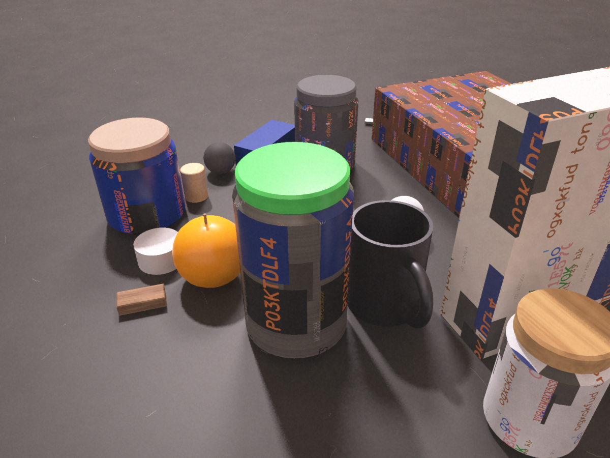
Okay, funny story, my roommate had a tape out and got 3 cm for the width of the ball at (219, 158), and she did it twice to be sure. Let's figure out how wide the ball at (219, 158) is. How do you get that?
True size = 3.0 cm (as stated)
Answer: 3.0 cm
